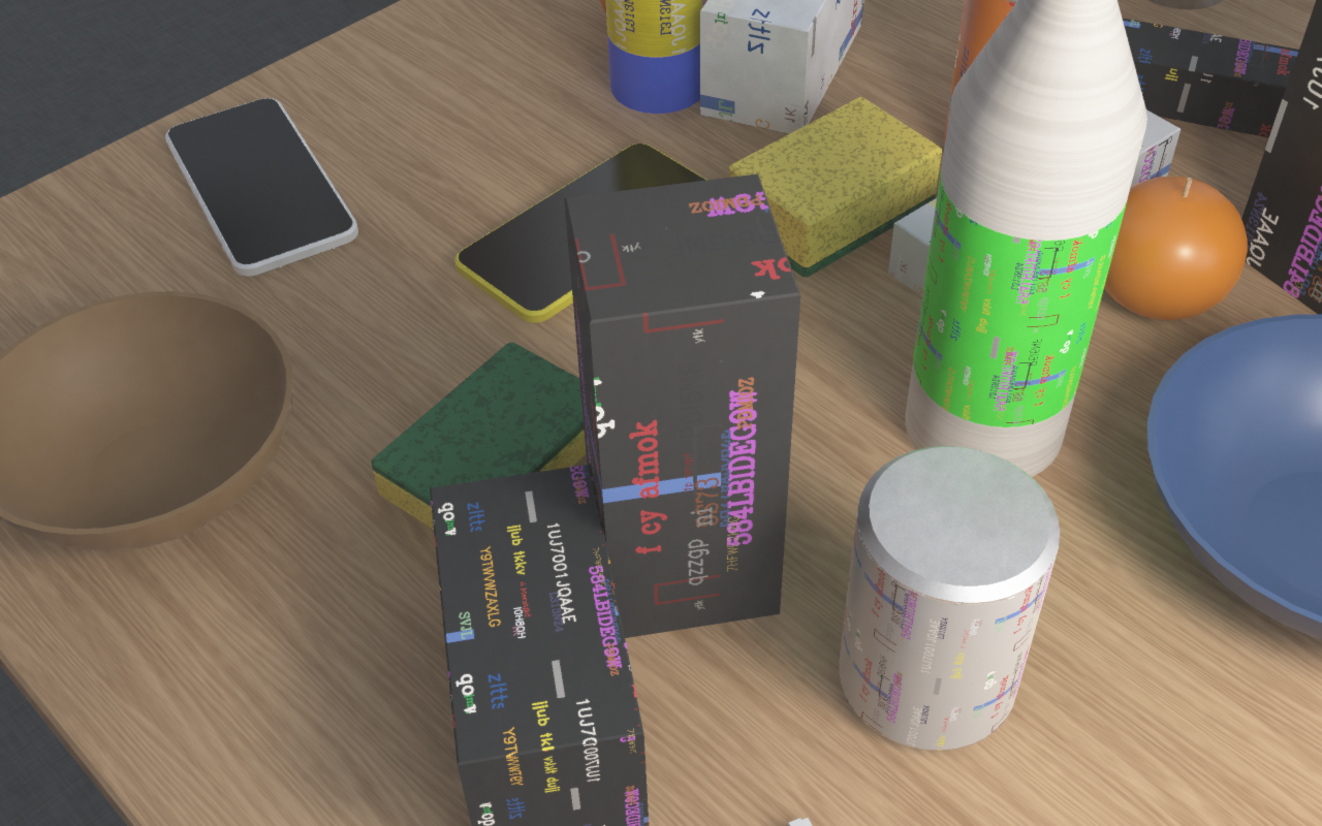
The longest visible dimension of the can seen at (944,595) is 125 mm.
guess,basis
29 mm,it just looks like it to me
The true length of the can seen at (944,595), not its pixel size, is 125 mm.
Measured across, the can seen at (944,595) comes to 71 mm.
